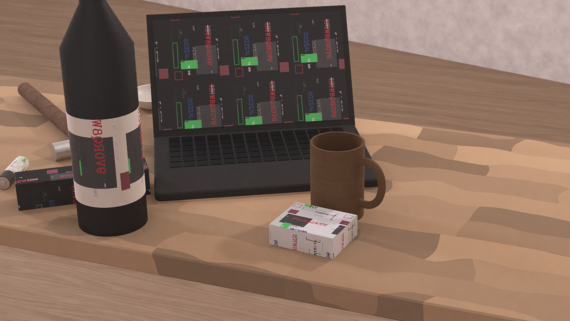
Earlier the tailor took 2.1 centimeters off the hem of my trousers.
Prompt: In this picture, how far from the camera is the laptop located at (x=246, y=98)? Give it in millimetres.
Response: 1547 mm

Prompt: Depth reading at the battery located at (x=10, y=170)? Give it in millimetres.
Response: 1401 mm

